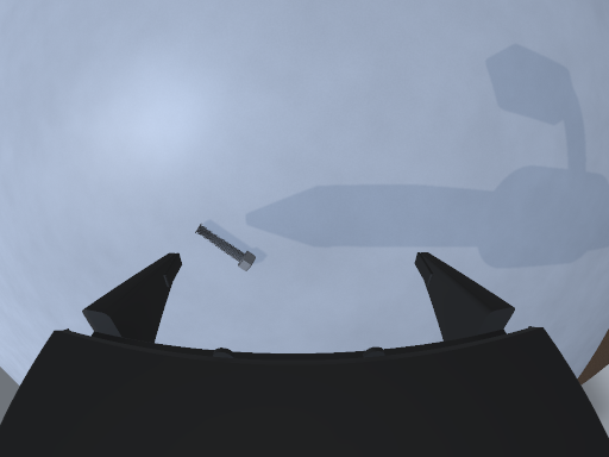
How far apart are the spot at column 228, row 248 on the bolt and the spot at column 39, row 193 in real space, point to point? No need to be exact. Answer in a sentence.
The distance is about 15cm.
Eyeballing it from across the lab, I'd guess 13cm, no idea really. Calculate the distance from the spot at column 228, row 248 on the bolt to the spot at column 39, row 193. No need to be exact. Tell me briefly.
Straight line: 15cm.
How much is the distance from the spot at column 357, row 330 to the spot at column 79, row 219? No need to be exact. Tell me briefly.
Around 20cm.
